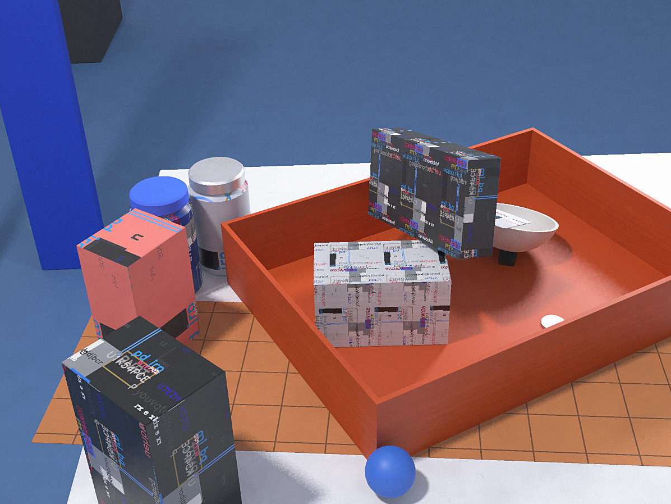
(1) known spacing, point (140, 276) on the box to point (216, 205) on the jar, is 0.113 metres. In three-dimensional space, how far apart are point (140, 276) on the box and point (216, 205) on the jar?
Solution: Straight line: 0.113 metres.
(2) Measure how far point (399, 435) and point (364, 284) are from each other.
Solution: 0.114 metres
